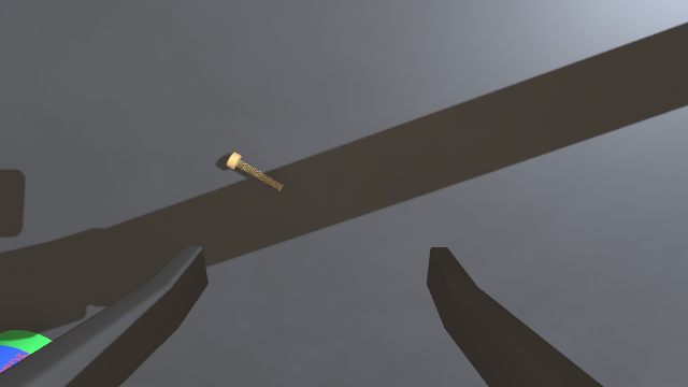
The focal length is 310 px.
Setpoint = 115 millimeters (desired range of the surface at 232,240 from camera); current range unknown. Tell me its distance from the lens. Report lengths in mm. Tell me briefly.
The camera depth at the surface at 232,240 is 217 millimeters.
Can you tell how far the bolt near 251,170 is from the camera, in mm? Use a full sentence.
In camera coordinates, the bolt near 251,170 has a depth of 190 millimeters.
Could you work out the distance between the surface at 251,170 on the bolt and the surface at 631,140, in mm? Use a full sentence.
The segment joining the surface at 251,170 on the bolt and the surface at 631,140 has a length of 224 millimeters.
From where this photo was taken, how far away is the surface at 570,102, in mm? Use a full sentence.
In camera coordinates, the surface at 570,102 has a depth of 176 millimeters.
